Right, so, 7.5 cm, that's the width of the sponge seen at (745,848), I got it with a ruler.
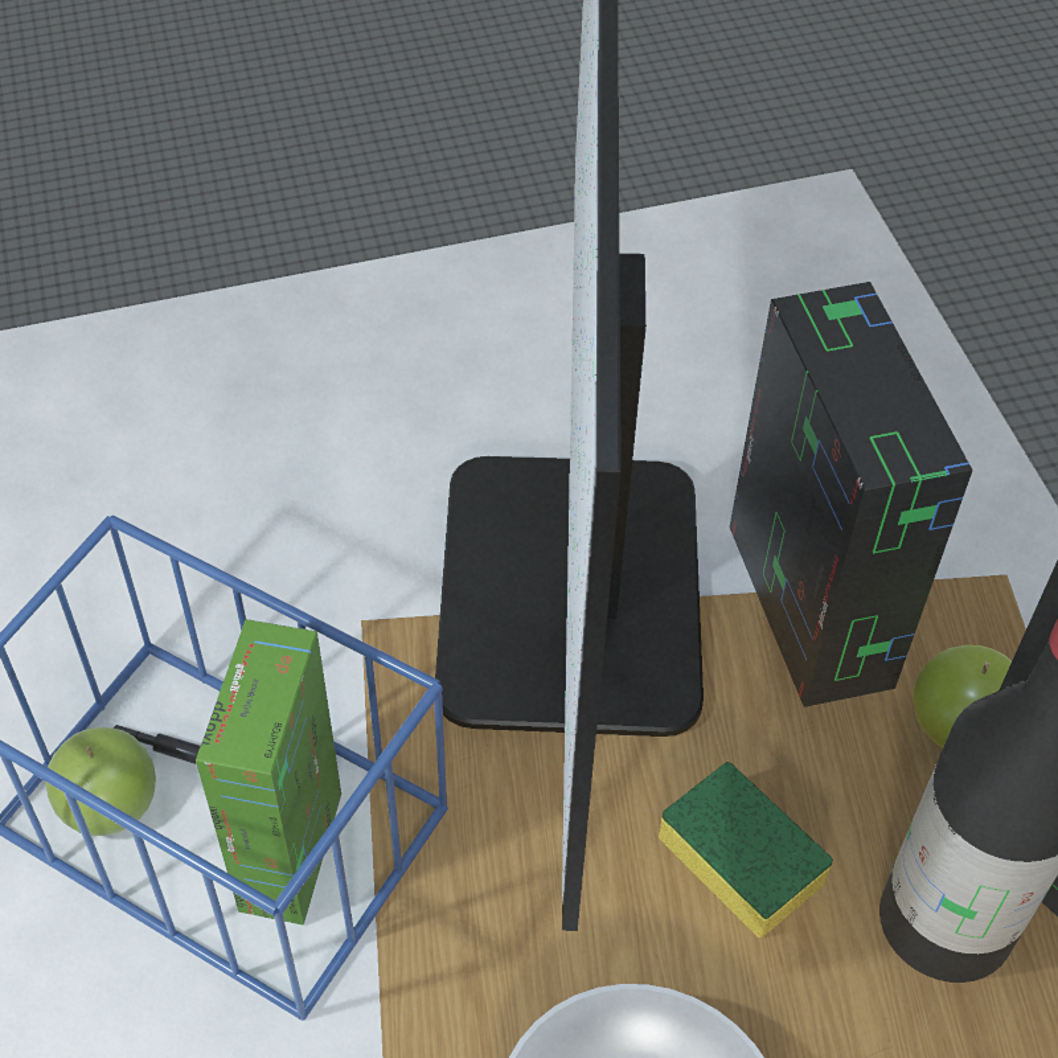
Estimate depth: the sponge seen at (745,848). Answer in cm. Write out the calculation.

Real span = 7.5 cm (from the question)
Endpoints: (706, 885), (781, 810)
Apparent span = sqrt((781 - 706)**2 + (885 - 810)**2) = 106 px
Focal length ~ 1660 px
Distance = focal length * real span / apparent span = 1660 * 7.5 / 106 = 117.5 cm
